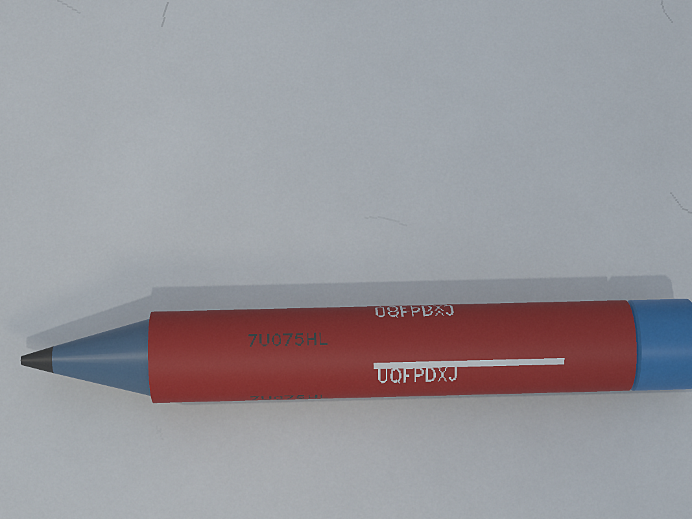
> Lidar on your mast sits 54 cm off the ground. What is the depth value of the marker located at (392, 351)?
approx. 29.1 cm
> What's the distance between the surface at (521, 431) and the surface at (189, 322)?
approx. 7.2 cm
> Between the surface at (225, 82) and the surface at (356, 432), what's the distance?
approx. 8.6 cm
